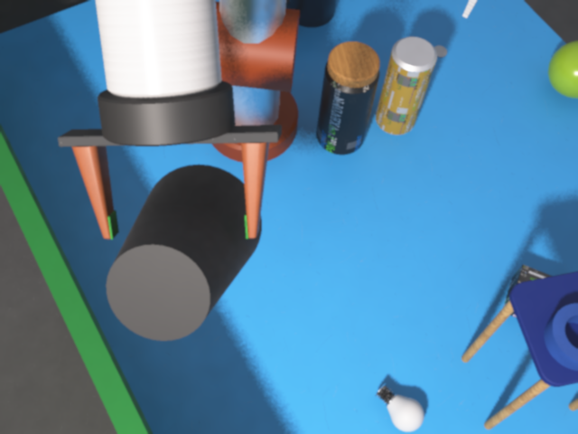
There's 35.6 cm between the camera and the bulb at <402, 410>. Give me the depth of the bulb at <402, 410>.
35.6 cm
